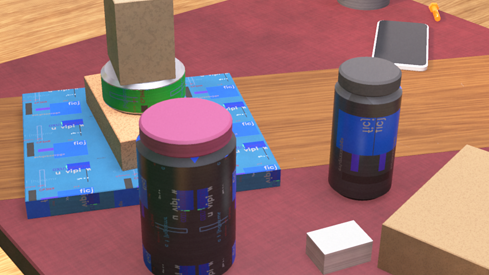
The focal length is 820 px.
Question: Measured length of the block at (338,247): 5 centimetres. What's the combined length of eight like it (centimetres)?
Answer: It works out to 40 centimetres.

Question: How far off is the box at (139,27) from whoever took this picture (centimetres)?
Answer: Depth: 71 centimetres.

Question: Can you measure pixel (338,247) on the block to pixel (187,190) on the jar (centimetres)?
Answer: It comes to 14 centimetres.

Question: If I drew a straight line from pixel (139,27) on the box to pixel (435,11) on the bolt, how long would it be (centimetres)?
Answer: I get 52 centimetres.

